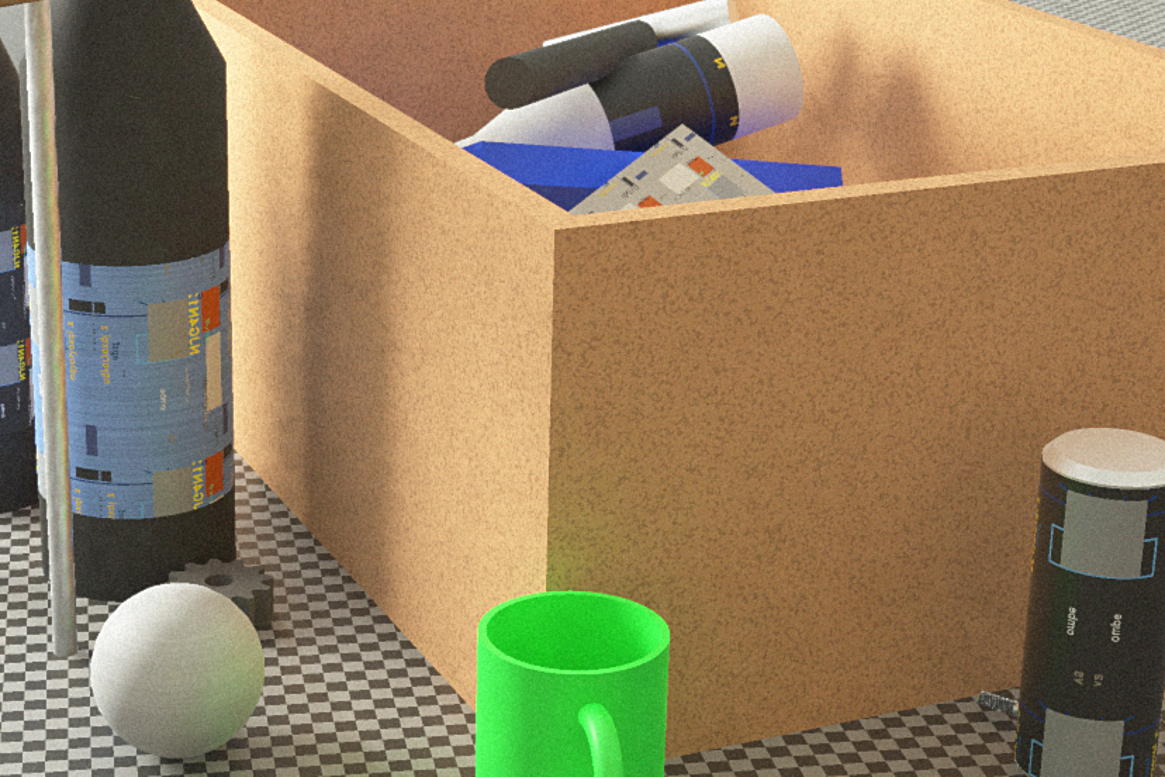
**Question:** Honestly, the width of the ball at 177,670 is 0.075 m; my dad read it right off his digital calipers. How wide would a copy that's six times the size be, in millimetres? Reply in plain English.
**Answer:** That comes to 450 mm.

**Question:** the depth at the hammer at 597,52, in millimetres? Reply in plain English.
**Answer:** 1457 mm.

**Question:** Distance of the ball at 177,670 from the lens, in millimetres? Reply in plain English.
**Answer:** 1063 mm from the camera.

